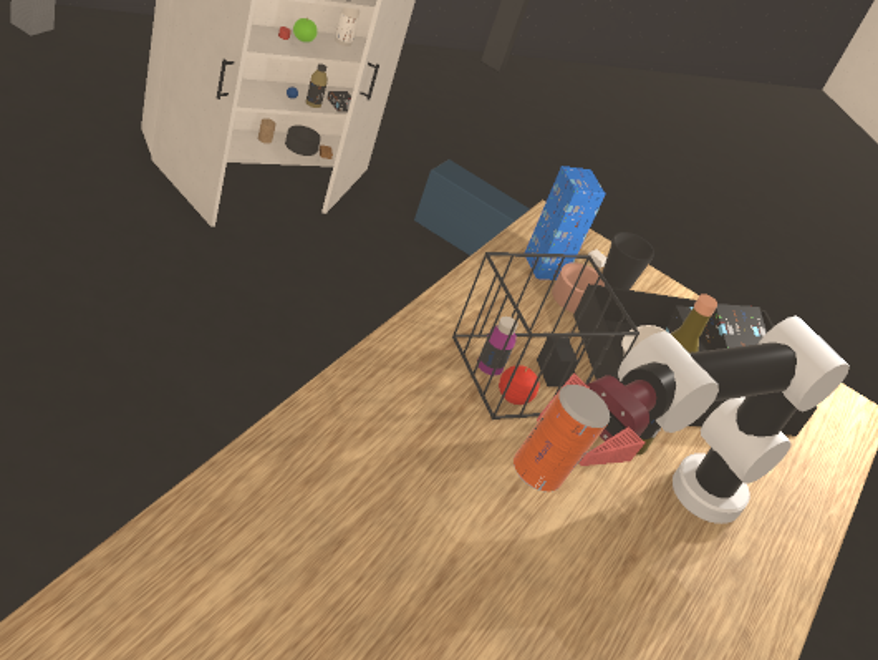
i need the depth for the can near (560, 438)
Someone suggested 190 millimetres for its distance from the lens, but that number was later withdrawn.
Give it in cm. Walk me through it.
Actual size ≈ 13.0 cm
Edges: (529, 483), (593, 393)
Size in the image = sqrt((593 - 529)^2 + (483 - 393)^2) = 110 px
Focal length ≈ 1050 px
Distance from the camera = focal length * actual size / size in the image = 1050 * 13.0 / 110 = 124.1 cm
